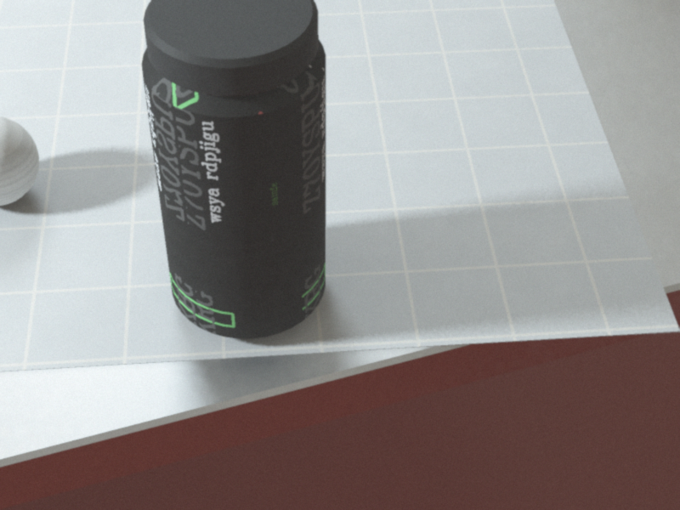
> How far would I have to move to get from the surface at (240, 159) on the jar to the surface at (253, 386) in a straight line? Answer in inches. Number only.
4
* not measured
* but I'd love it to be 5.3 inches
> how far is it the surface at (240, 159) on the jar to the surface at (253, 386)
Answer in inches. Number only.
4
